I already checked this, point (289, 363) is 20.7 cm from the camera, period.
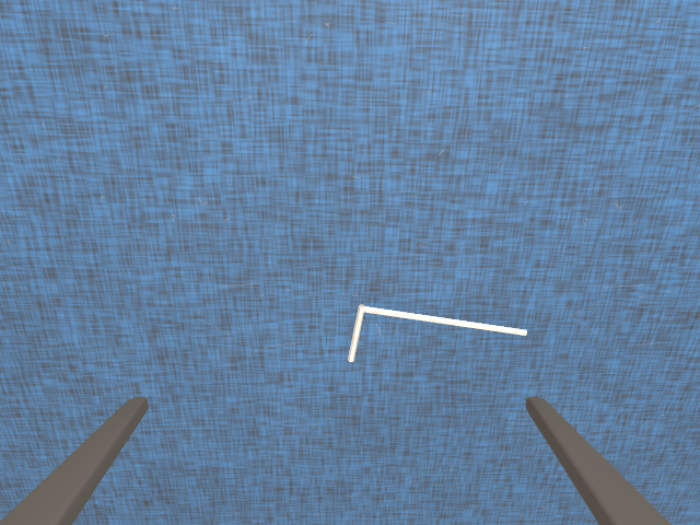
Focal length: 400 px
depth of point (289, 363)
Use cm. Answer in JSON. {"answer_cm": 20.7}
